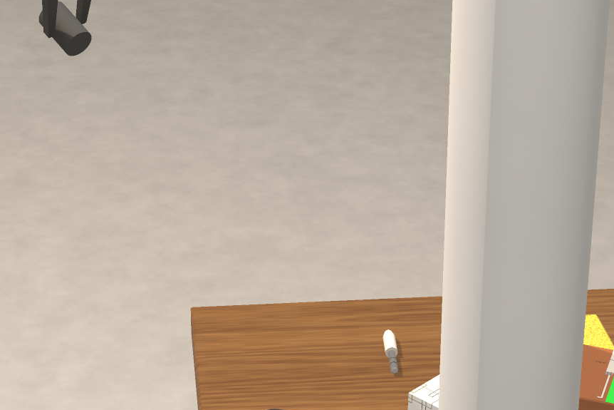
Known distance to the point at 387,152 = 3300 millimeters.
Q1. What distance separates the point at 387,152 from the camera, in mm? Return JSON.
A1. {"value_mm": 3300}

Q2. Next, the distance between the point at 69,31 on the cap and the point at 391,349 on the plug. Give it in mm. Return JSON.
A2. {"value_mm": 479}

